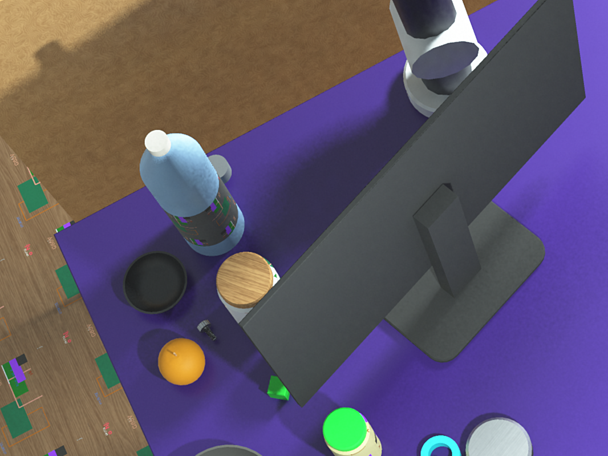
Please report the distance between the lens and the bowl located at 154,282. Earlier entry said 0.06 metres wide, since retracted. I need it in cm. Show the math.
Actual size ≈ 9.0 cm
Opposite edges: (123, 282), (186, 282)
Size in pixels = 186 - 123 = 63 px
Focal length ≈ 1870 px
Distance from the camera = focal length · actual size / size in pixels = 1870 · 9.0 / 63 = 267.1 cm
